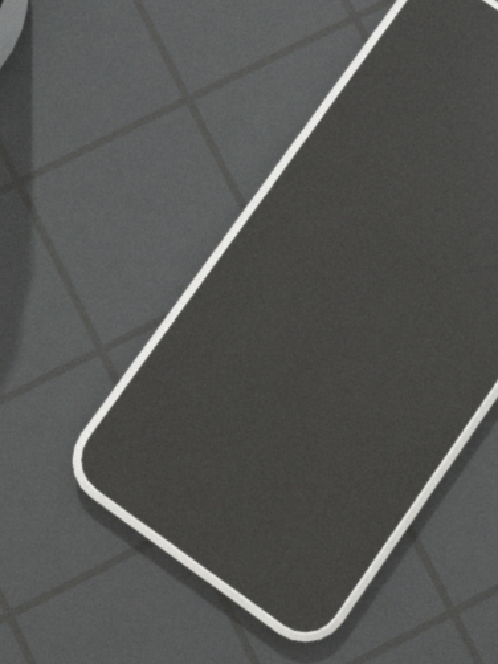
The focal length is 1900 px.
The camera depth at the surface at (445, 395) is 43.7 cm.
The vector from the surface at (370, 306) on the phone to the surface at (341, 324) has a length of 0.8 cm.
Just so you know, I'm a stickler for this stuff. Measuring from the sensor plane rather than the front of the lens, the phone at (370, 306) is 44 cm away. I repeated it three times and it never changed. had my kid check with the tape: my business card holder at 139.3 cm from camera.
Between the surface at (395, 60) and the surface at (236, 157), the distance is 4.4 cm.
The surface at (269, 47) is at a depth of 45.8 cm.
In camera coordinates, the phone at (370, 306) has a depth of 44 cm.
